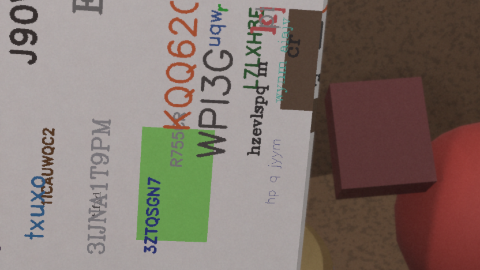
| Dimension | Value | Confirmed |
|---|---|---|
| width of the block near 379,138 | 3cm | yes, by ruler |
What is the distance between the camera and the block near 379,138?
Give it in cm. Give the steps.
Actual size ≈ 3.0 cm, as given
Edge pixels: (329, 143), (429, 131)
Apparent size = √((429 - 329)² + (143 - 131)²) = 101 px
Focal length ≈ 880 px
Depth = focal length × actual size / apparent size = 880 × 3.0 / 101 = 26.1 cm
